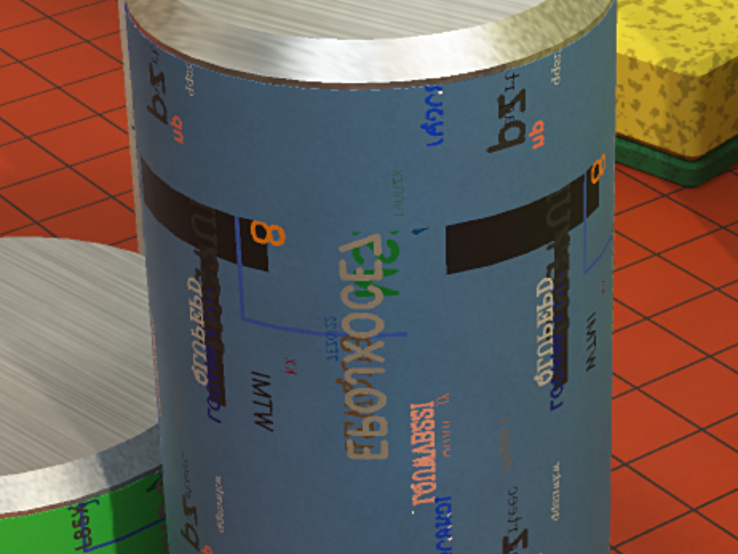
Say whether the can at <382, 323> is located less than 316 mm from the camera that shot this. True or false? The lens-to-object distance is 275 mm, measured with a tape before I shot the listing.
True
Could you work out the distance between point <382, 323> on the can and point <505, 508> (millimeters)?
28 mm
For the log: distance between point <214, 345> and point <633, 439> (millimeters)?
106 mm
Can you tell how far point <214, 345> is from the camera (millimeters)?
284 mm
